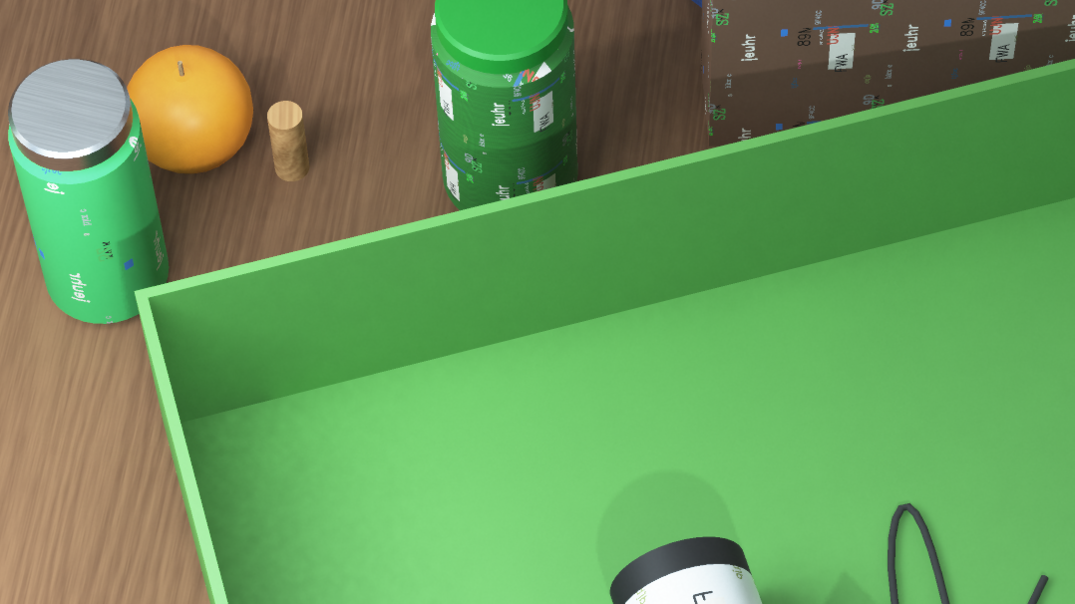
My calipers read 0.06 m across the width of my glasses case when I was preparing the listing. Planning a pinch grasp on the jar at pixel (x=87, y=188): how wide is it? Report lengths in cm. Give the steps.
Depth ≈ 172.5 cm
Endpoints: (26, 206), (150, 174)
Span in pixels = sqrt((150 - 26)^2 + (206 - 174)^2) = 128 px
Focal length ≈ 3570 px
True span = depth * span in pixels / focal length = 172.5 * 128 / 3570 = 6.2 cm
